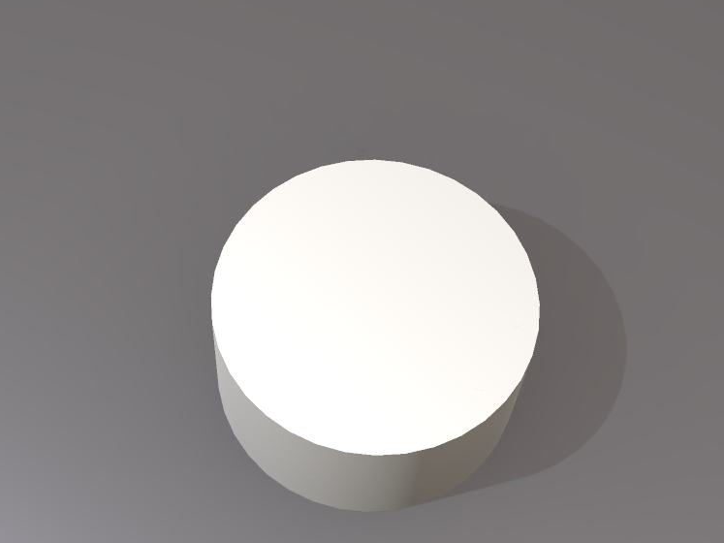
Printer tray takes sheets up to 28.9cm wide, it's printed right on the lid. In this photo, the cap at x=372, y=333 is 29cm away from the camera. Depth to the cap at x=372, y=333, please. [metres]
0.29
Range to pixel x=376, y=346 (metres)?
0.289
